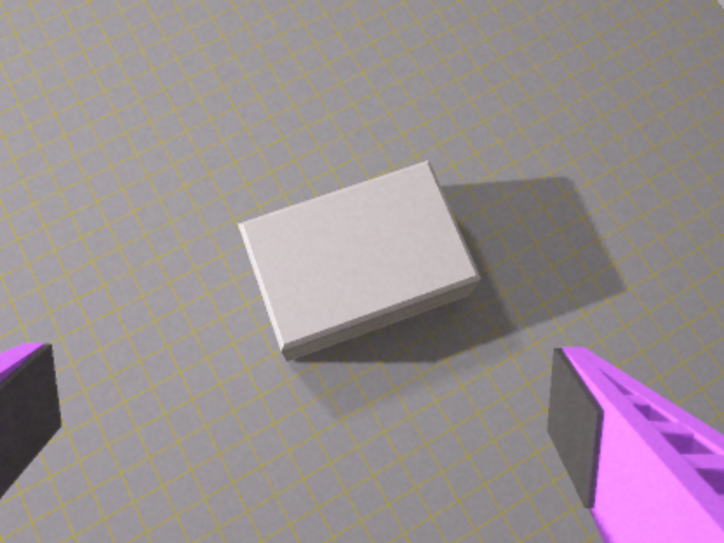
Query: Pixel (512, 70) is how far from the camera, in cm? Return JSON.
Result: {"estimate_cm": 22}
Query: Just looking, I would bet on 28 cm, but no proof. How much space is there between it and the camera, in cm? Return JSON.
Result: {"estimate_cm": 22}
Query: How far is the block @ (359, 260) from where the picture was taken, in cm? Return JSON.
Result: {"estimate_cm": 18}
